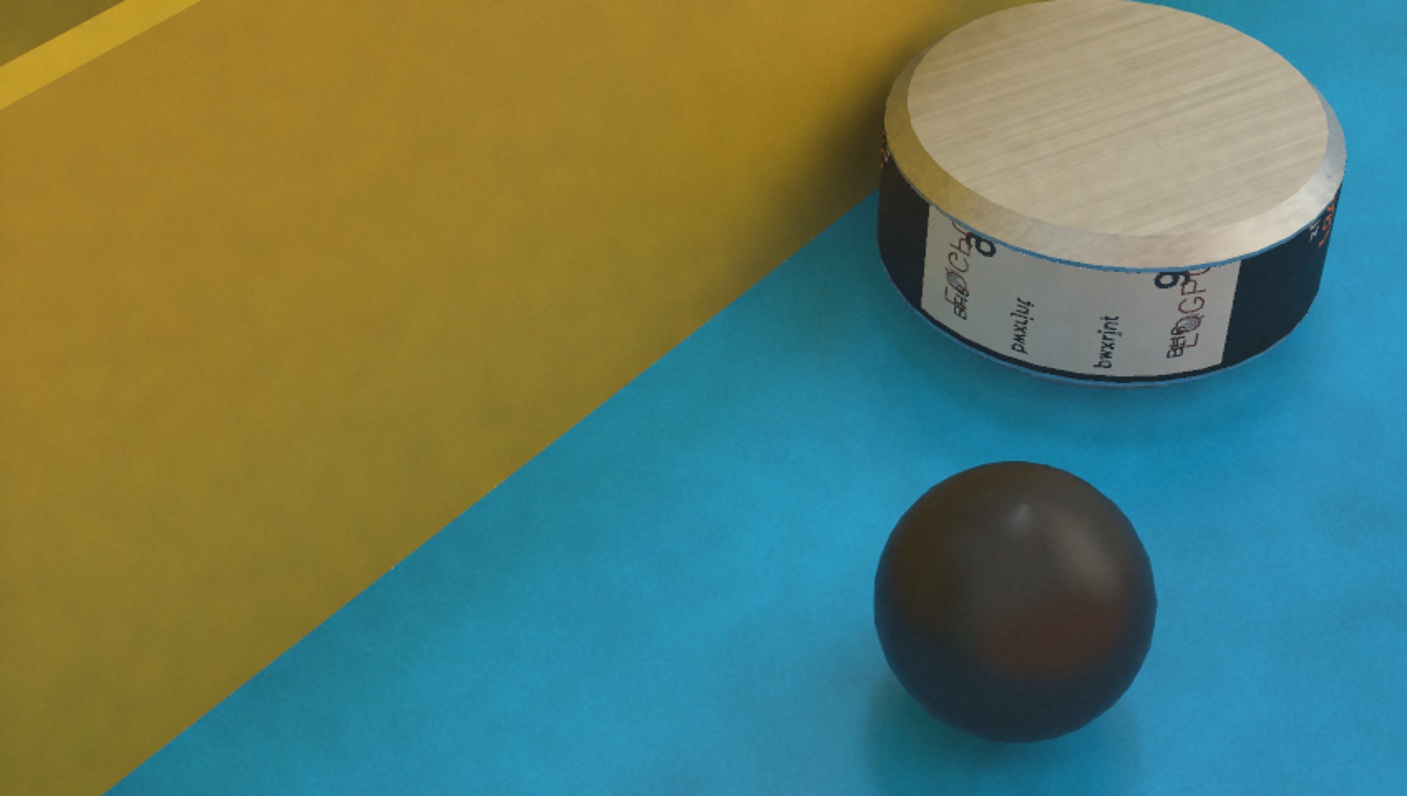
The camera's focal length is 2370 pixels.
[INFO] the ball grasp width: 0.04 metres
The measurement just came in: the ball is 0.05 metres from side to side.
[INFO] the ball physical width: 0.05 metres
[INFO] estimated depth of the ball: 0.41 metres
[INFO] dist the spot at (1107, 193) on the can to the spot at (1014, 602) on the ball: 0.13 metres
